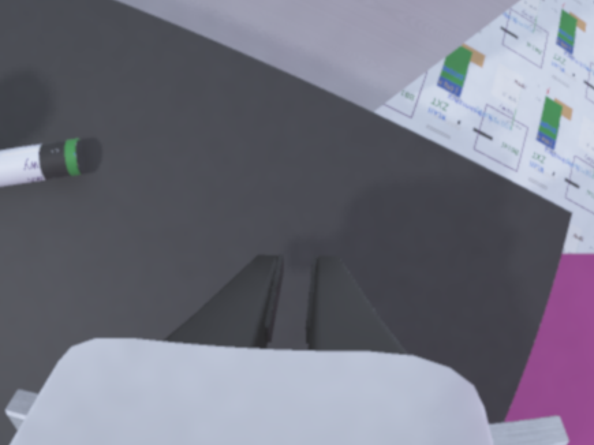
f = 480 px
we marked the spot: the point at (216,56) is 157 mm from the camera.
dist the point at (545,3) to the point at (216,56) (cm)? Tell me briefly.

89.8 centimeters

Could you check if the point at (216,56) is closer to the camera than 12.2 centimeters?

nope

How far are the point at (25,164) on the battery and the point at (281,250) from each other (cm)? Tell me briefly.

I get 8.9 centimeters.

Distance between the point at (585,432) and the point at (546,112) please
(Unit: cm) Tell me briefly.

Straight line: 71 centimeters.

